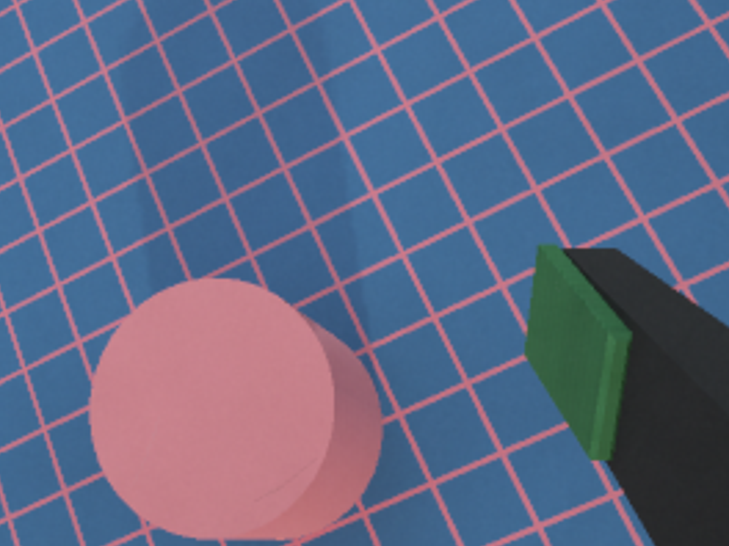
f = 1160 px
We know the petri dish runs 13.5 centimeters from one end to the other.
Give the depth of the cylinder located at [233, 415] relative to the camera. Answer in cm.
16 centimeters or so.
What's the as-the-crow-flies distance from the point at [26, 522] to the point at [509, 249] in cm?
Somewhere around 9.5 centimeters.
